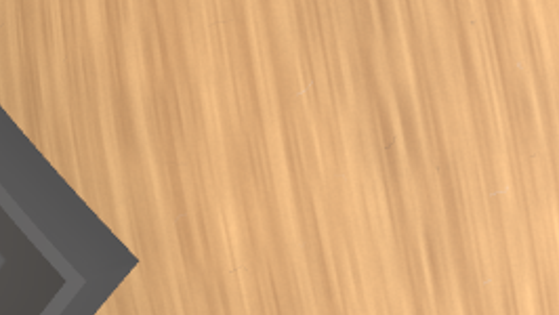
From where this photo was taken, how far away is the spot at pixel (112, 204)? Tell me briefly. 6.5 inches from the camera.
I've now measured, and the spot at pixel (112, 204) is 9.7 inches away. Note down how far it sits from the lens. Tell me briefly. No need to estimate: it's 9.7 inches.
